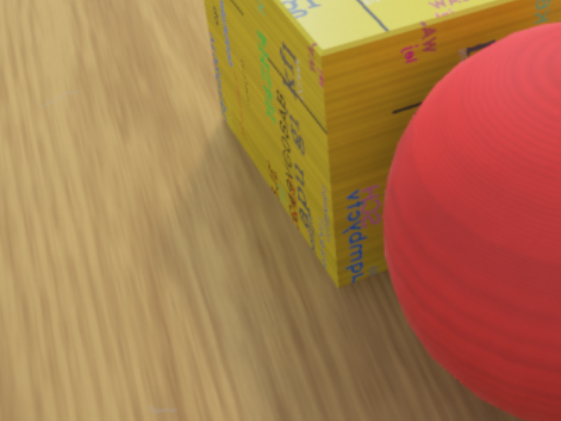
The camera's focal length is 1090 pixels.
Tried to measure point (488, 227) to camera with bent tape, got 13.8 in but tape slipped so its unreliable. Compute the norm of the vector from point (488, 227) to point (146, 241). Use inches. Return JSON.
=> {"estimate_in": 4.6}
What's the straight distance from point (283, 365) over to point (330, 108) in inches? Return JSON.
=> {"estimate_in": 2.3}
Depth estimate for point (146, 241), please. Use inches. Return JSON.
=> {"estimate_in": 10.8}
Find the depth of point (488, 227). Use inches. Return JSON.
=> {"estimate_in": 7}
